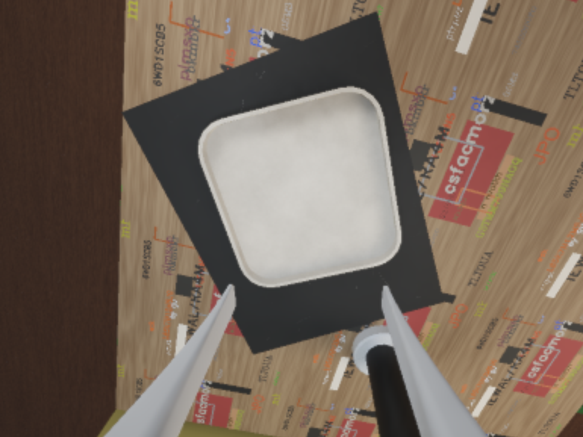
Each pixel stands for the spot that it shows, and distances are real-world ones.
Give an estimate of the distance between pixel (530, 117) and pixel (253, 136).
341 mm

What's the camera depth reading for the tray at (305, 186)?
395 mm

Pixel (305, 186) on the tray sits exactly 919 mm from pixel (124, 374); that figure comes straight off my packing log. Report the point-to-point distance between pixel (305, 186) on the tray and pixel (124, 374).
919 mm

